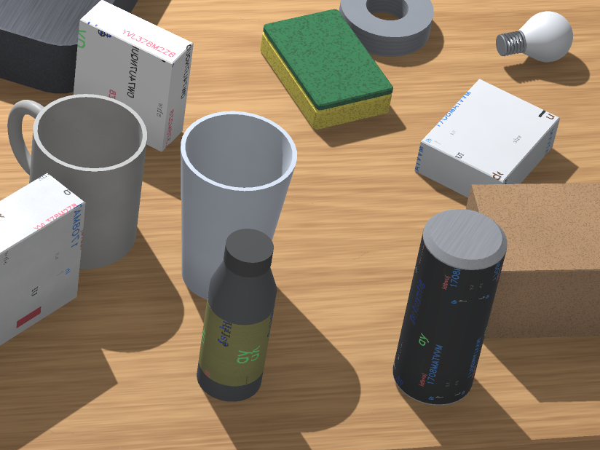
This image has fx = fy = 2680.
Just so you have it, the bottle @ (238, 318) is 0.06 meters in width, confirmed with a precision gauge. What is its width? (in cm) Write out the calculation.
Actual size = 6.0 cm (from the question)
So the width is 6.0 cm.
